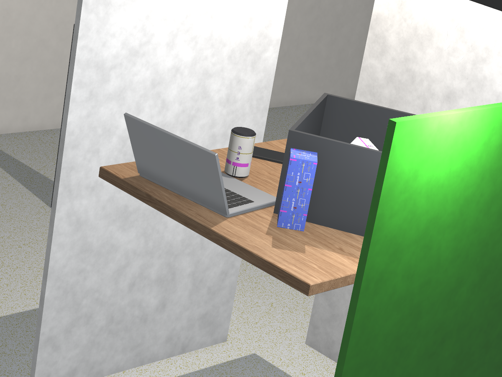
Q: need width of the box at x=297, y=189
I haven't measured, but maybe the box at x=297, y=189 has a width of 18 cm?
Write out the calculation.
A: Distance ≈ 326.5 cm
Endpoints: (283, 187), (311, 192)
Size in pixels = √((311 − 283)² + (192 − 187)²) = 28 px
Focal length ≈ 1360 px
Physical size = distance × size in pixels ÷ focal length = 326.5 × 28 ÷ 1360 = 6.7 cm
